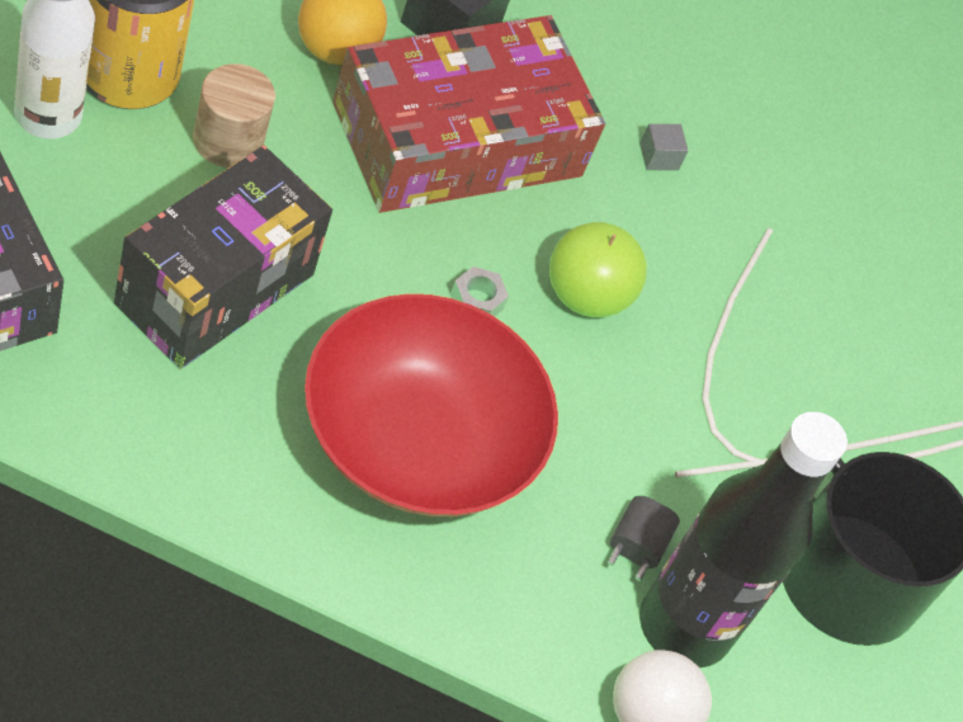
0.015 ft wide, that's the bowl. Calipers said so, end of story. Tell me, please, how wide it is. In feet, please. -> I think there's been a mix-up: it looks like 0.5 ft, not 0.015 ft.
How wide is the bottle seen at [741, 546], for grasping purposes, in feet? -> 0.2 ft
